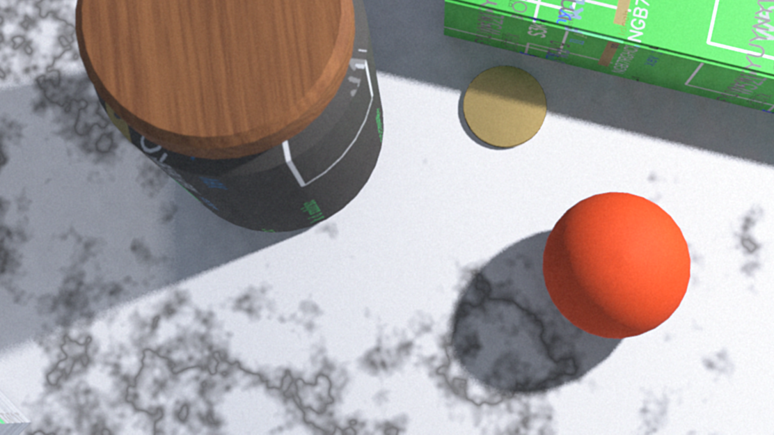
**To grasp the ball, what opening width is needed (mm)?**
39 mm

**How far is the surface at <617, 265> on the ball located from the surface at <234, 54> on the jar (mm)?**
121 mm

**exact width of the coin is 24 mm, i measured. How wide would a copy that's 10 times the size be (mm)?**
240 mm

